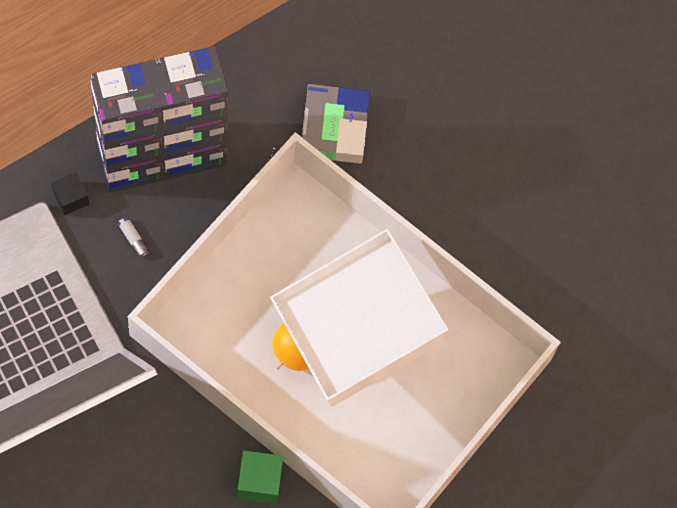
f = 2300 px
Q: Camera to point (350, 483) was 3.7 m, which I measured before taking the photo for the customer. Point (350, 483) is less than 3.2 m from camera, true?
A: no
